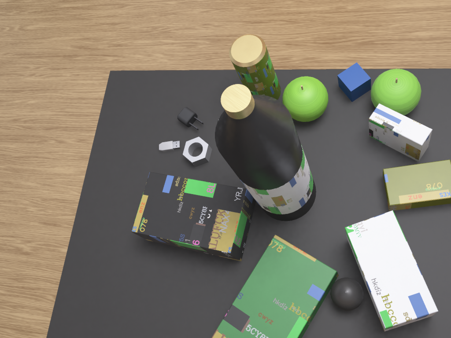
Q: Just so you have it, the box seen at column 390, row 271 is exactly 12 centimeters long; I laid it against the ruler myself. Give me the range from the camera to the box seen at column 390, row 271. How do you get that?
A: True span = 12.0 cm (as stated)
Opposite edges: (369, 218), (411, 322)
Span in pixels = √((411 - 369)² + (322 - 218)²) = 112 px
Focal length ≈ 520 px
Depth = focal length × true span / span in pixels = 520 × 12.0 / 112 = 55.7 cm
